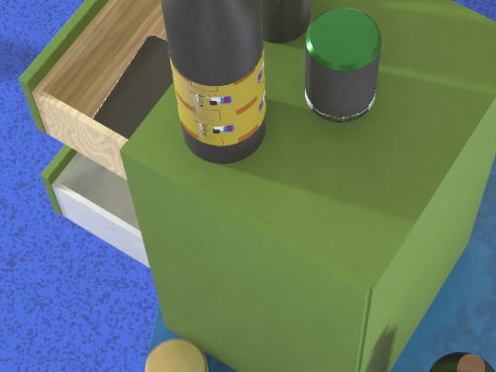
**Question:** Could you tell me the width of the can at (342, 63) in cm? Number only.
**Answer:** 7.2

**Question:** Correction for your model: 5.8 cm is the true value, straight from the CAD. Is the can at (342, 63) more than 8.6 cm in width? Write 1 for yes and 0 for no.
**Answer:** 0

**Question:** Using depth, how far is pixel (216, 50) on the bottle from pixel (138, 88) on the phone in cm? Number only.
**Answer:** 31.2

